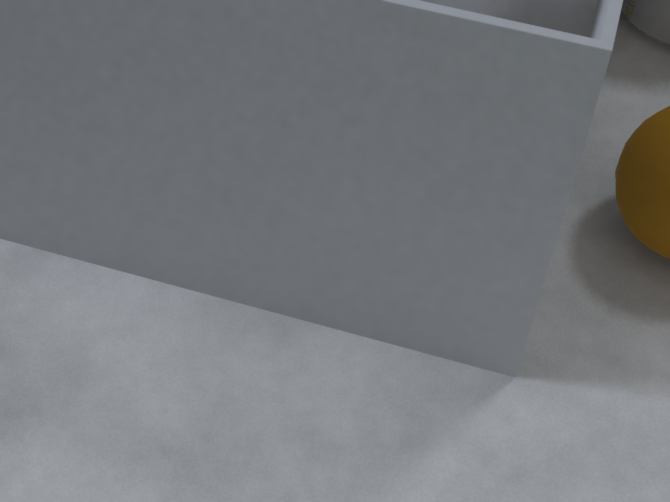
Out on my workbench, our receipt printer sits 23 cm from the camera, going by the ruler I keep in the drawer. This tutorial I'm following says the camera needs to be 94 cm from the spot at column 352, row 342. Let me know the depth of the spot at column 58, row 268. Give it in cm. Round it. 49 cm.
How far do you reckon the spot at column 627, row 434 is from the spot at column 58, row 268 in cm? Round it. Looks like 25 cm.
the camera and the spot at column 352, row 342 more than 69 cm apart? no
